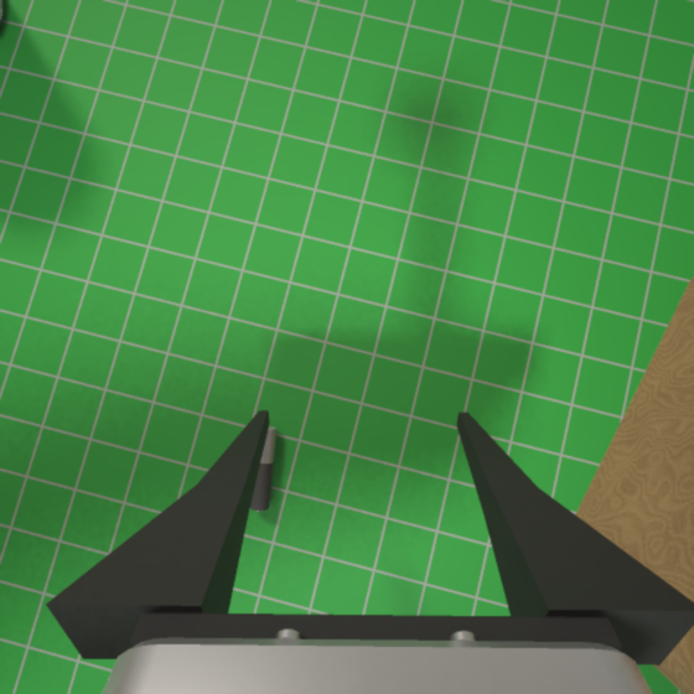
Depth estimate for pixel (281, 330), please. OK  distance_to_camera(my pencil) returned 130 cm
23.5 cm
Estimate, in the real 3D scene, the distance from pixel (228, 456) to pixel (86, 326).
16.6 cm
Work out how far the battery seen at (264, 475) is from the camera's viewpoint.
21.9 cm
